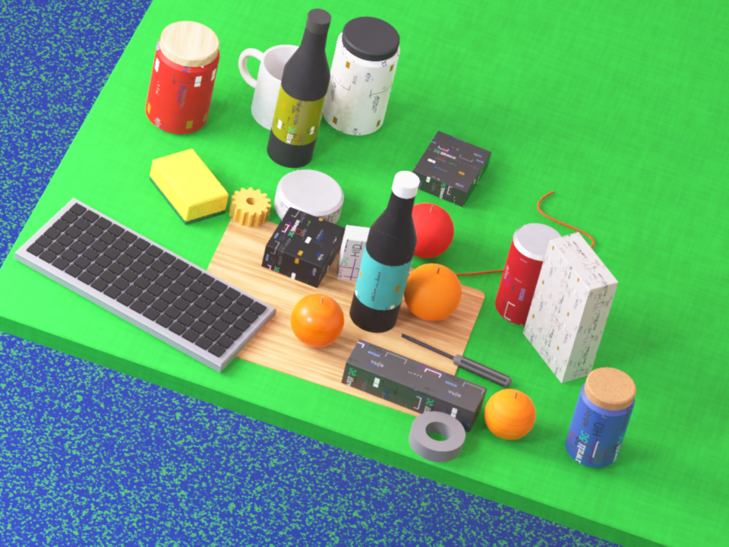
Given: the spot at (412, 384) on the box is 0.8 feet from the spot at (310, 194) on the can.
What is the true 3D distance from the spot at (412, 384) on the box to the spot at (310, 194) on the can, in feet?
0.8 feet.
